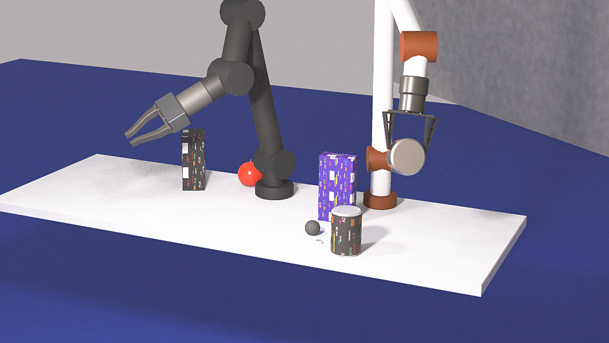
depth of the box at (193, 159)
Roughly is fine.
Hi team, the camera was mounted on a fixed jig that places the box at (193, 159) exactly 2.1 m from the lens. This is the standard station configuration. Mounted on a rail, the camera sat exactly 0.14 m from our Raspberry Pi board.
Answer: 2.1 m
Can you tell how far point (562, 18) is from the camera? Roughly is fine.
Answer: ~4.5 m
